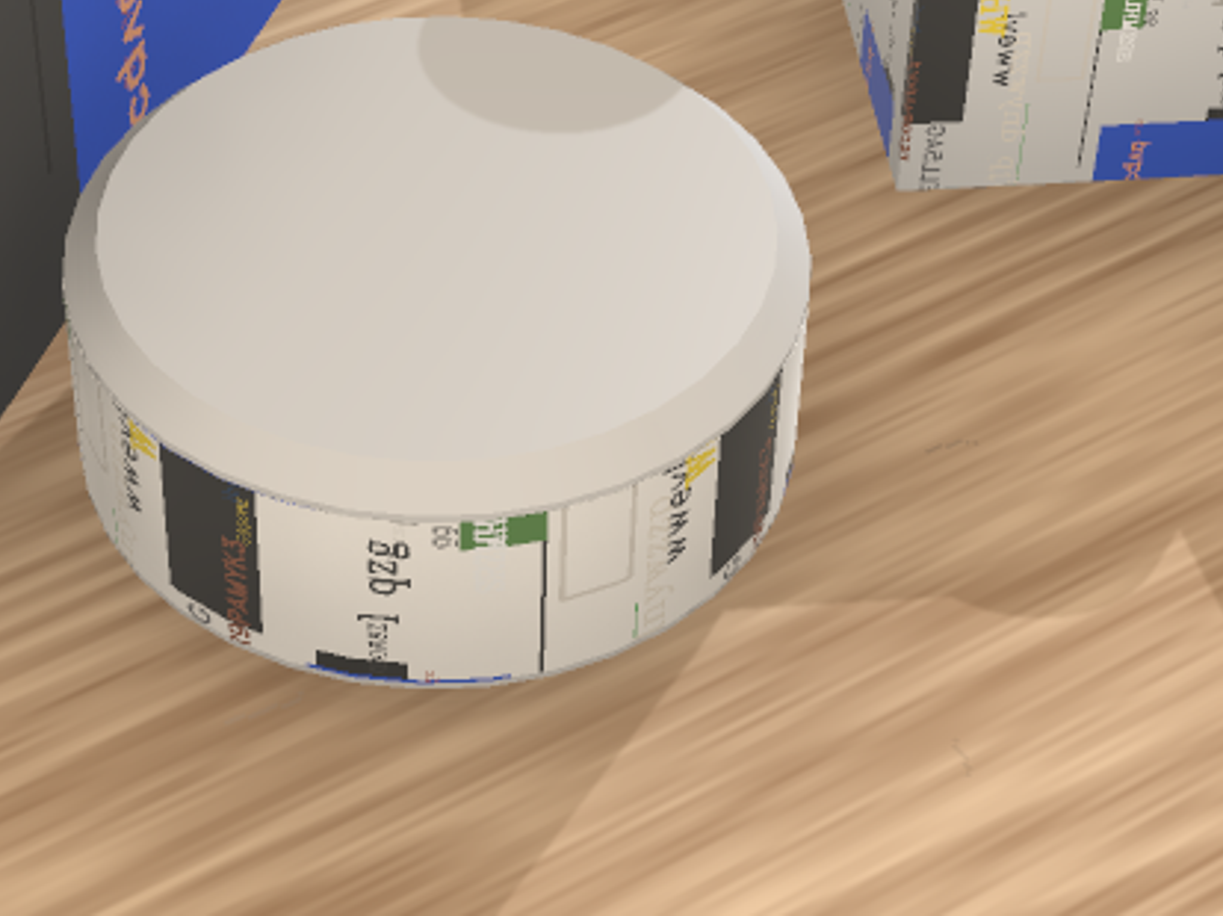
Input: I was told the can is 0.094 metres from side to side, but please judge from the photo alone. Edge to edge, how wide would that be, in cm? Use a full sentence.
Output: The true width of the can is 8.1 centimetres.
